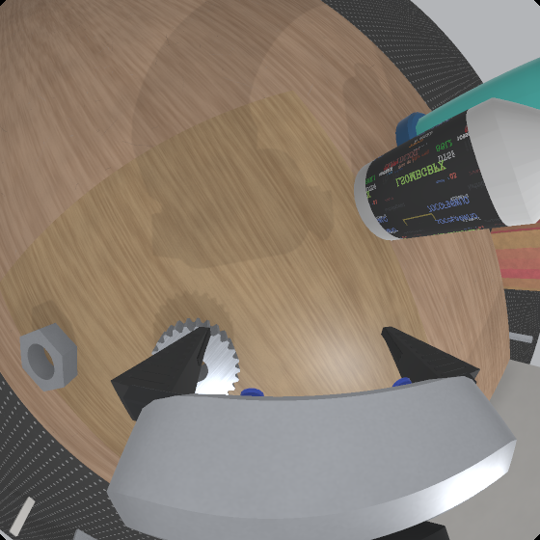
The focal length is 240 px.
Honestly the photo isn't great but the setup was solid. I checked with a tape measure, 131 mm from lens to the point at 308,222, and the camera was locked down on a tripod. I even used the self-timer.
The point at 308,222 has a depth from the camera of 131 mm.
